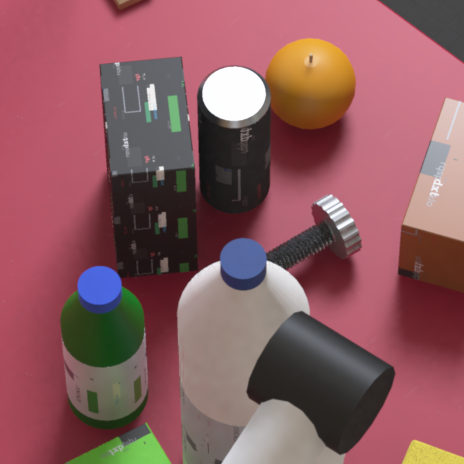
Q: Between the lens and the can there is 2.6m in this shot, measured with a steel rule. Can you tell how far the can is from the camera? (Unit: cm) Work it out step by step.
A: Distance ≈ 260.0 cm (as stated)
Answer: 260.0 cm
